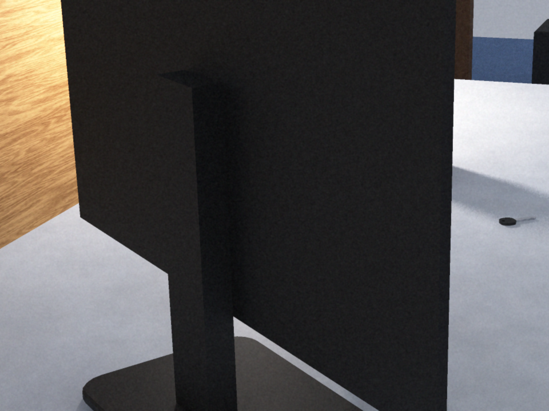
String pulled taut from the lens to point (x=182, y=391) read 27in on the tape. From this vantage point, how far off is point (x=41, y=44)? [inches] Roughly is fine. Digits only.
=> 55
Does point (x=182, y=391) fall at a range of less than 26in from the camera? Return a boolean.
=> false
